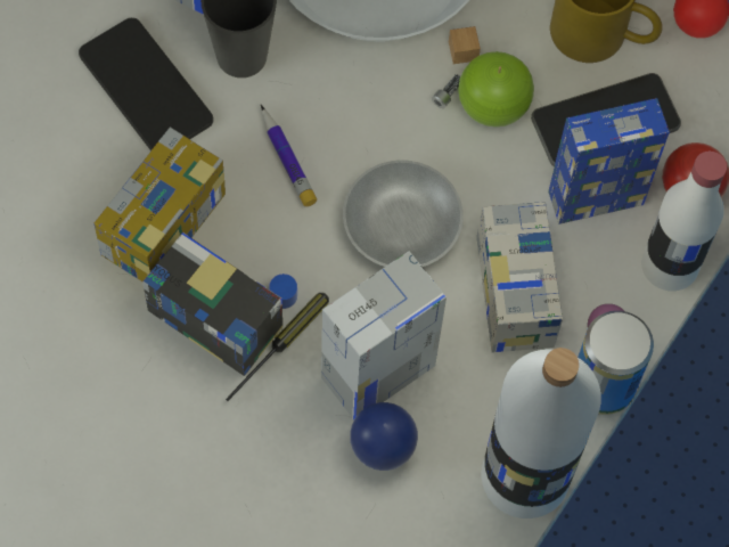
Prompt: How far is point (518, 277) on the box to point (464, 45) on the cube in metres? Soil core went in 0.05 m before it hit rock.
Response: 0.3 m

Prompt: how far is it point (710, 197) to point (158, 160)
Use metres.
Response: 0.55 m

